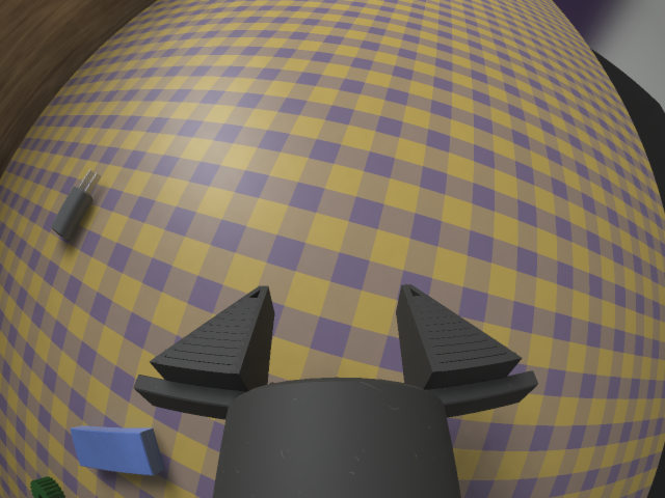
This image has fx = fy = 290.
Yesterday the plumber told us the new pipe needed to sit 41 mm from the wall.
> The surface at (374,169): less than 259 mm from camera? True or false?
true
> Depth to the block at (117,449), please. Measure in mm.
around 106 mm
